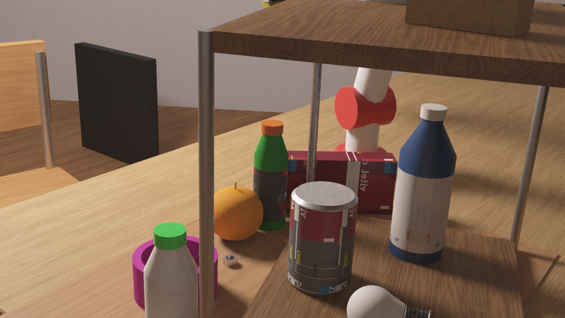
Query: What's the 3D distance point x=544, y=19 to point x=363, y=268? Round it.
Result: about 35 centimeters
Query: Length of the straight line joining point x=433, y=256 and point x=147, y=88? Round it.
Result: about 238 centimeters
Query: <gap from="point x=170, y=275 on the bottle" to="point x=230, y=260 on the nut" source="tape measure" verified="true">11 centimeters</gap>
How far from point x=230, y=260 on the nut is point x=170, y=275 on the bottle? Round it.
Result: 11 centimeters
